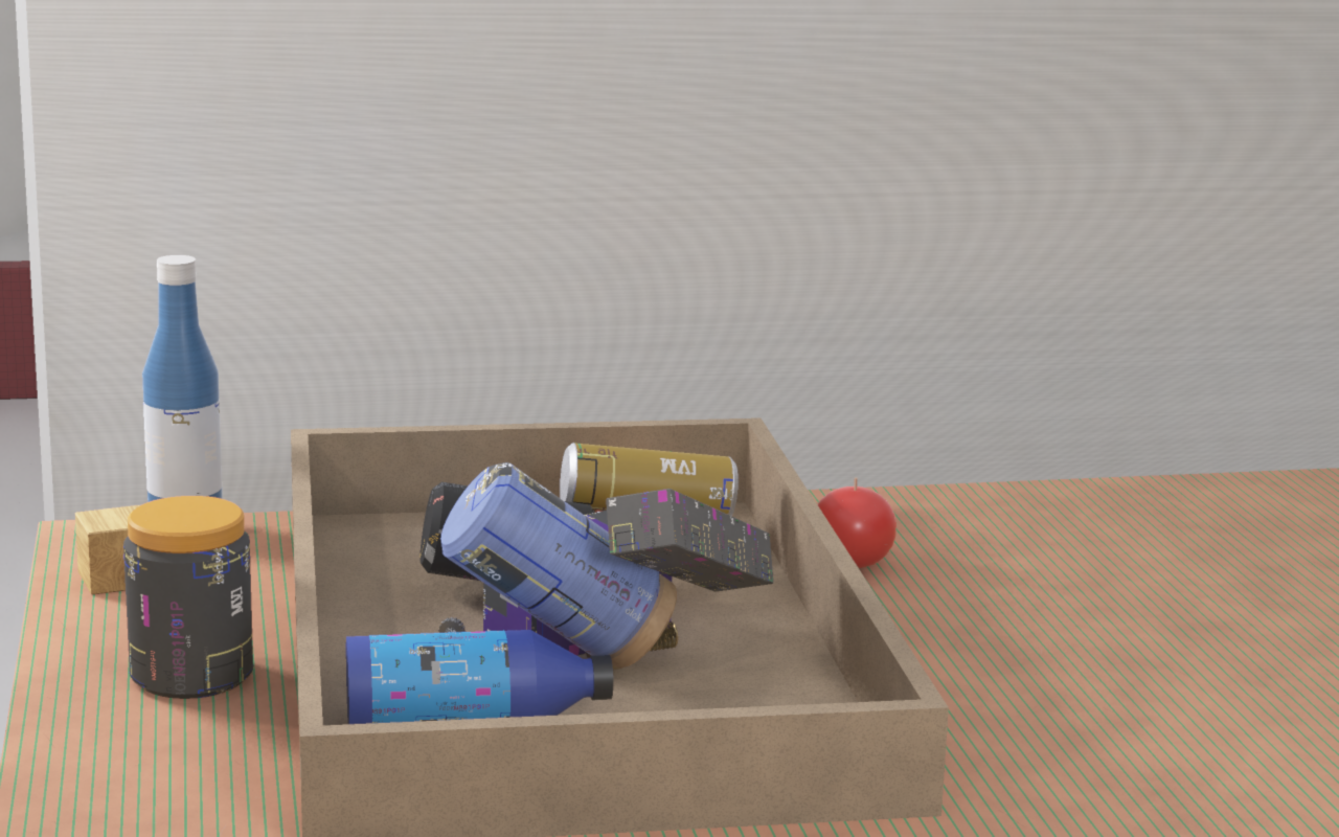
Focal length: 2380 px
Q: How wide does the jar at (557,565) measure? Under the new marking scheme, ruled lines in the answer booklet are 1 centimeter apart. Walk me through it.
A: Distance ≈ 159.4 cm
Edge pixels: (528, 612), (591, 521)
Size in pixels = √((591 - 528)² + (612 - 521)²) = 111 px
Physical size = distance · size in pixels / focal length = 159.4 · 111 / 2380 = 7.4 cm
